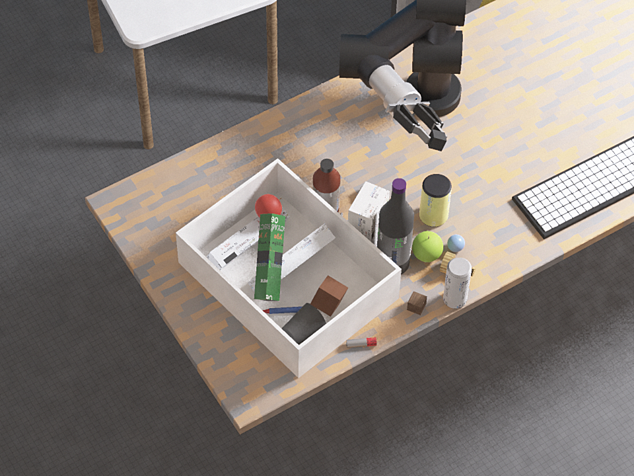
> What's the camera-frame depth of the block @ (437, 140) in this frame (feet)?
13 ft
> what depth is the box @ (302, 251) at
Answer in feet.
12.9 ft
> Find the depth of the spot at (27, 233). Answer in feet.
15.9 ft
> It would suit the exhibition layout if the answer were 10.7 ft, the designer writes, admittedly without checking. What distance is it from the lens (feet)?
15.9 ft
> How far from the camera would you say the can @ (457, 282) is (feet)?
12.8 ft
